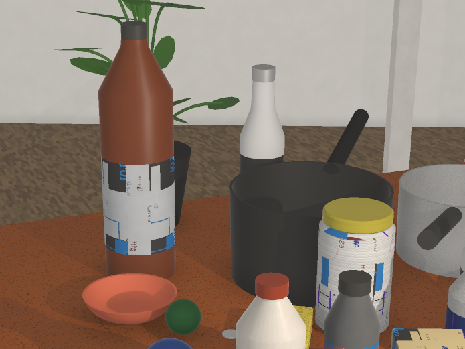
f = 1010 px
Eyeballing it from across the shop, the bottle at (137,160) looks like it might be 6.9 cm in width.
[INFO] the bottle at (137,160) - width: 8.5 cm
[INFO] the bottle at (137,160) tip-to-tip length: 30 cm
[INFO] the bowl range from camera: 119.9 cm
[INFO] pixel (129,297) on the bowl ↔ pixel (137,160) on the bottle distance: 16.2 cm
